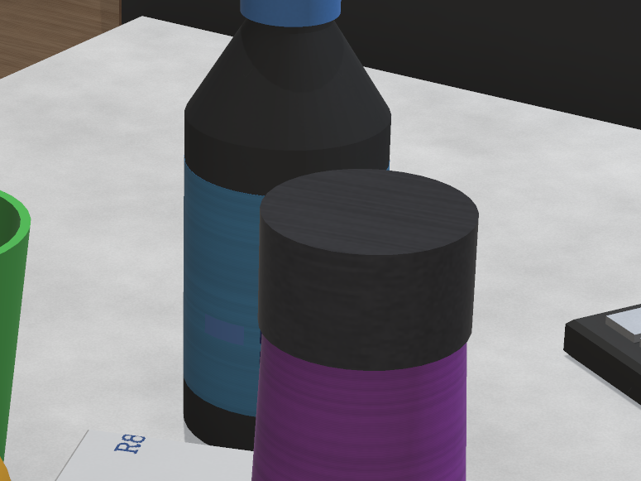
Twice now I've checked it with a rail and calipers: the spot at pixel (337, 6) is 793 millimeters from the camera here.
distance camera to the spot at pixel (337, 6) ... 793 millimeters
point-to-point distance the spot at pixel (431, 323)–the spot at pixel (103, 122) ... 781 millimeters
